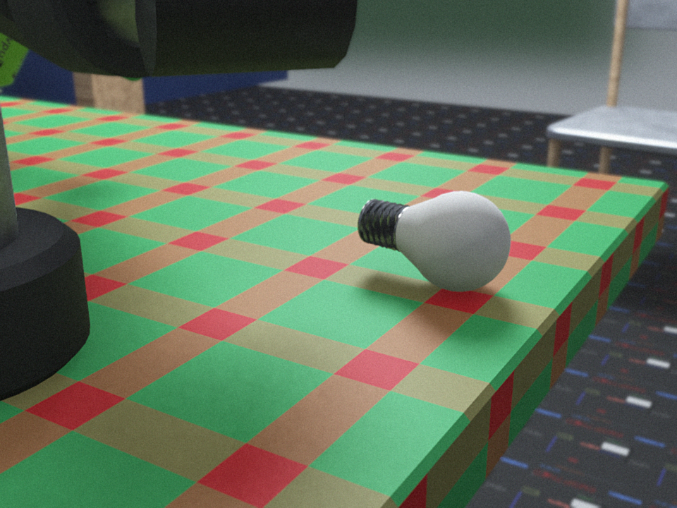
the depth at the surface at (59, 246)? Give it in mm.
217
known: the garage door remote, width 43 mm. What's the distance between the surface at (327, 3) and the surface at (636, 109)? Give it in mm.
2181
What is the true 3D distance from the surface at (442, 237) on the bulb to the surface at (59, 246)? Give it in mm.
116
